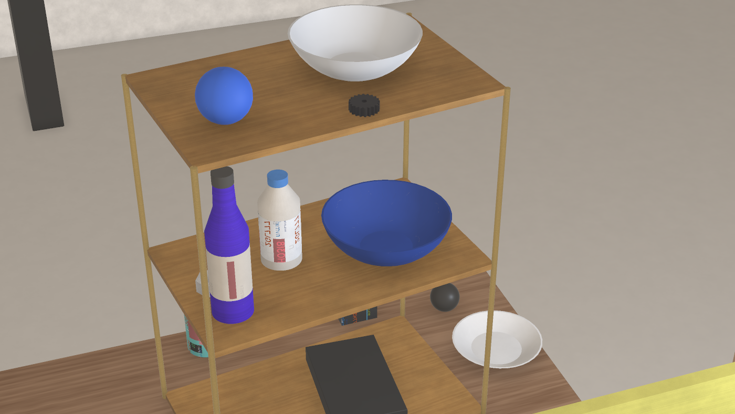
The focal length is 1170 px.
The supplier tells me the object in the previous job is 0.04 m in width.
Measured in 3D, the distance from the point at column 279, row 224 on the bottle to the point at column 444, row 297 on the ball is 0.51 m.
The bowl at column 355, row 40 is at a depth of 1.68 m.
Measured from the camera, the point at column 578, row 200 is 4.1 m away.
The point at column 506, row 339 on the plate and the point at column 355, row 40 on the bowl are 0.67 m apart.
